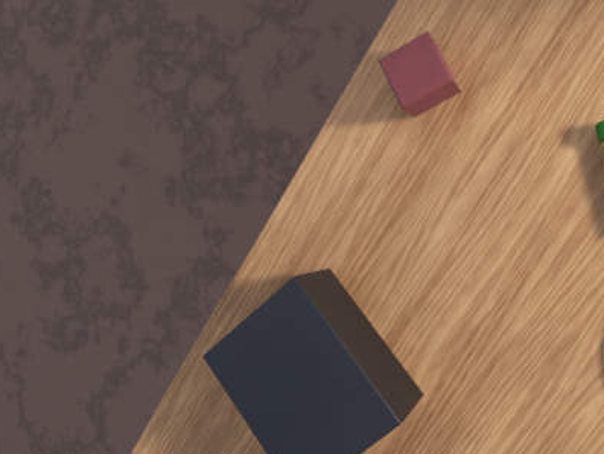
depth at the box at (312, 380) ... 32.4 cm
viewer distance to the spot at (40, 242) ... 172.3 cm
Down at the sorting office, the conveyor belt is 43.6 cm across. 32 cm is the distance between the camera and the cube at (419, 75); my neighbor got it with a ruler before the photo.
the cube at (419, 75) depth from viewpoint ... 32 cm
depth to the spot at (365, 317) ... 36.6 cm
